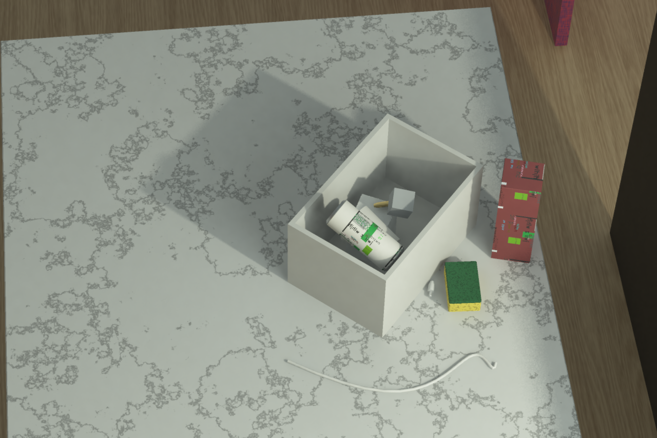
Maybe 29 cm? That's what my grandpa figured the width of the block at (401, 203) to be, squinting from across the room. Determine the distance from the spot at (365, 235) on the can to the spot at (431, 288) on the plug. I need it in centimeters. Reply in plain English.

Roughly 21 cm.

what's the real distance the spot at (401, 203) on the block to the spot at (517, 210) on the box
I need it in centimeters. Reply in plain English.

Around 20 cm.

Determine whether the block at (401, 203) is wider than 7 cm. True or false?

False.

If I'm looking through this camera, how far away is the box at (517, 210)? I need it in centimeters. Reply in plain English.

Roughly 350 cm.

